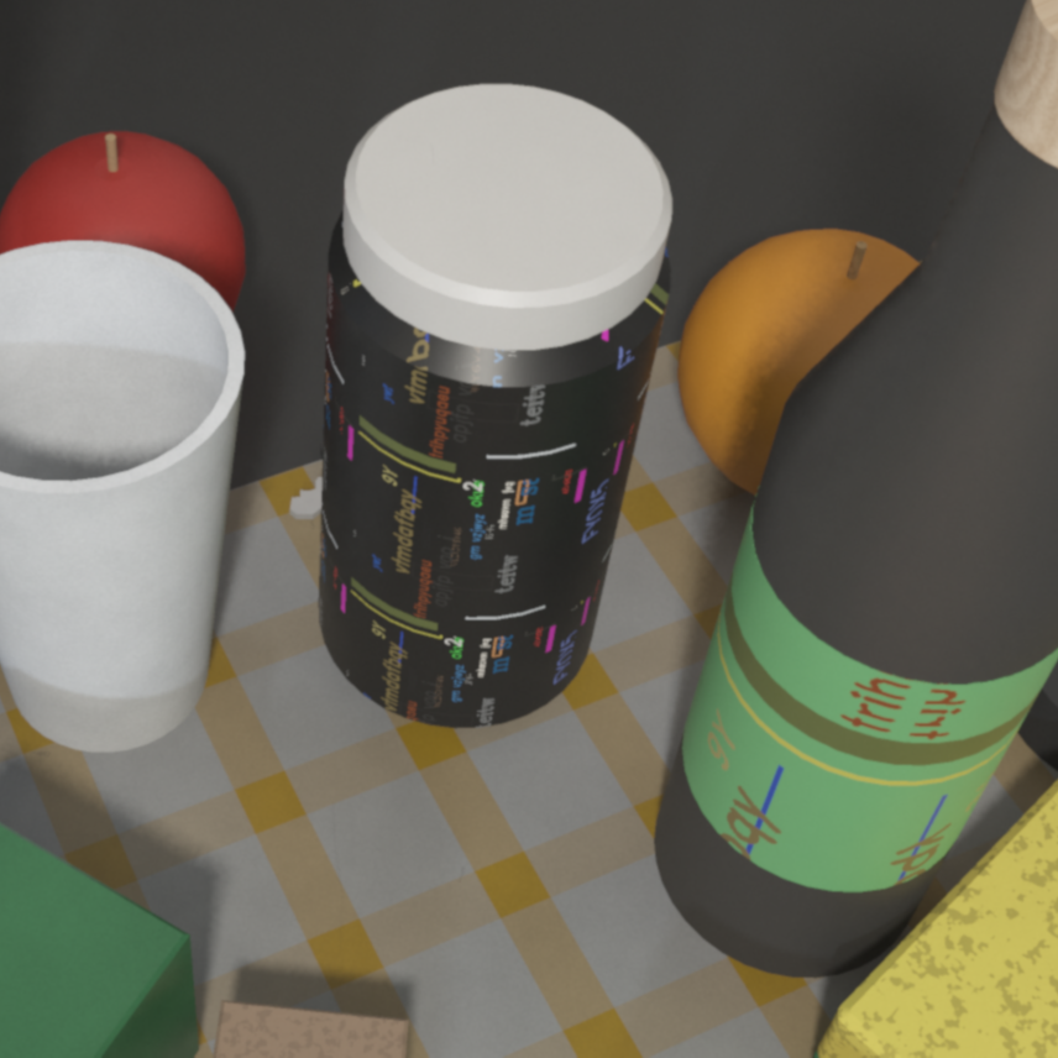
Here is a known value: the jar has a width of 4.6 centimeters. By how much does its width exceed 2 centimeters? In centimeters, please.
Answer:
That would be 2.6 centimeters.
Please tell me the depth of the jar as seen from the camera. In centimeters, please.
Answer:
25.4 centimeters.
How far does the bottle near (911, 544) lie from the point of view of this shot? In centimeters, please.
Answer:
21.8 centimeters.
